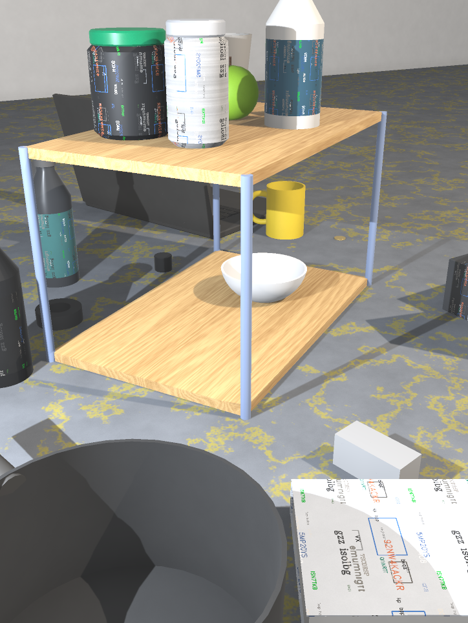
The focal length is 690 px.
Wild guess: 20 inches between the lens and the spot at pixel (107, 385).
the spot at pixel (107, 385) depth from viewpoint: 30.1 inches
